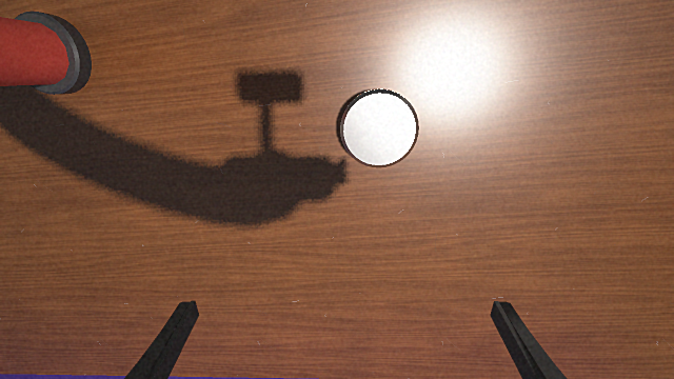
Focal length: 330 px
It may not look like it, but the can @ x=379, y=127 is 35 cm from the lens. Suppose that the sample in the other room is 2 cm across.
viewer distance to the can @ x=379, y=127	35 cm
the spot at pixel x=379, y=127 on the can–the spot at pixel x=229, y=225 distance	25 cm
